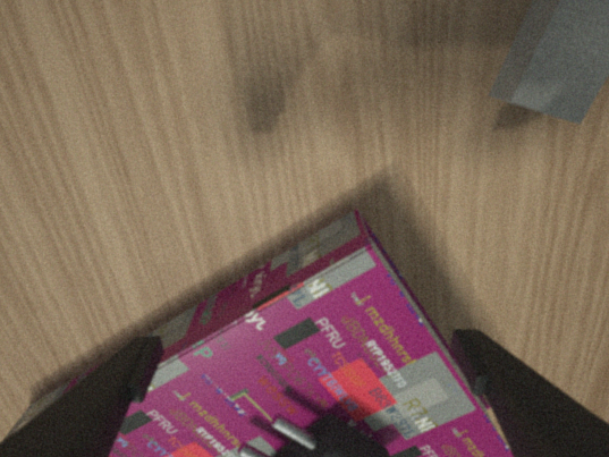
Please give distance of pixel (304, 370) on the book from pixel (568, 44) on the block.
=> 12.7 cm
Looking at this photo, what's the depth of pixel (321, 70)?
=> 11.9 cm
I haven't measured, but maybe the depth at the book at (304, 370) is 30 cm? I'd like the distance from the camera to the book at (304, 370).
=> 13.4 cm
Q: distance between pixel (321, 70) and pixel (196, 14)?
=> 4.1 cm
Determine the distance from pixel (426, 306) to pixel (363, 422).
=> 5.1 cm
